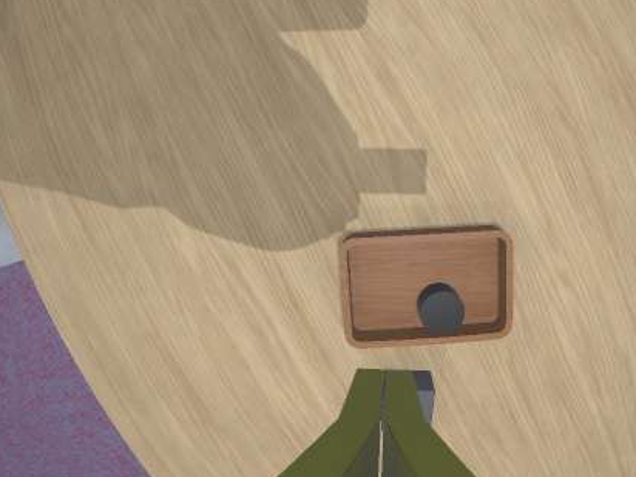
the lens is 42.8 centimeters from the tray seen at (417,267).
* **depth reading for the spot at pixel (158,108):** 43.9 centimeters
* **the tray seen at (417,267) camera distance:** 42.8 centimeters
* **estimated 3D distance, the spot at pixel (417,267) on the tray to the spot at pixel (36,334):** 138.1 centimeters
